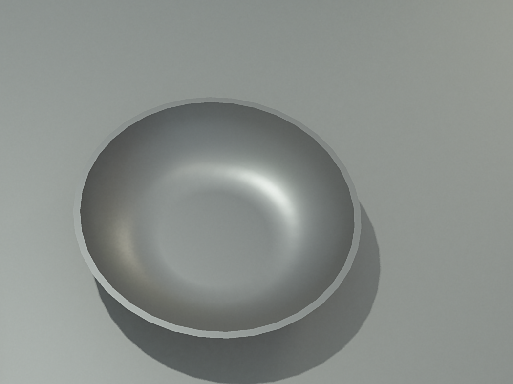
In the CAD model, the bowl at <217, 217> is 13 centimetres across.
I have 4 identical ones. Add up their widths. 52 centimetres
